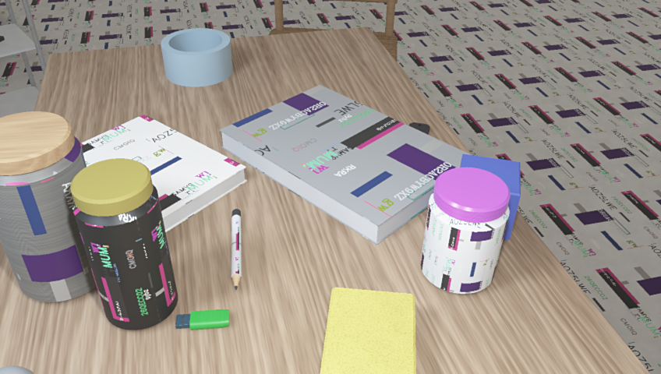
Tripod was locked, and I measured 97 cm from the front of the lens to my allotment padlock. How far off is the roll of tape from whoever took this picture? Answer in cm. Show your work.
Real size ~ 9.4 cm
Edges: (163, 60), (231, 54)
Size in the image = sqrt((231 - 163)**2 + (60 - 54)**2) = 68 px
Focal length ~ 600 px
Distance from the camera = focal length * real size / size in the image = 600 * 9.4 / 68 = 82.9 cm
